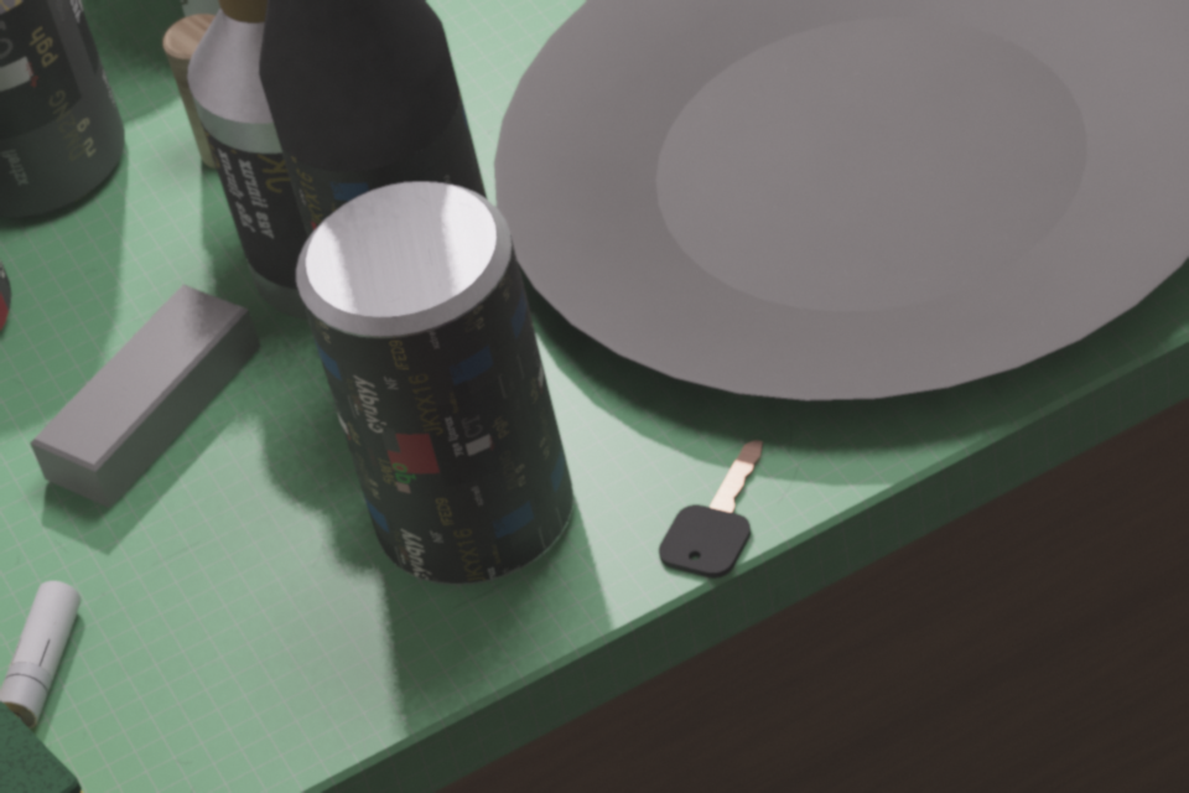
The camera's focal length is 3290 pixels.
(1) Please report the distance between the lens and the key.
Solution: 41.3 inches
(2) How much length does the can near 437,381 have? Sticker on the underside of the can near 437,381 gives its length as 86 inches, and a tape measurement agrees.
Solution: About 5.2 inches, going by the photo. Is 86 inches a typo?
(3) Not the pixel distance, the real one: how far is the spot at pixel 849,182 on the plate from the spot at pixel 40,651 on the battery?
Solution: 12.8 inches
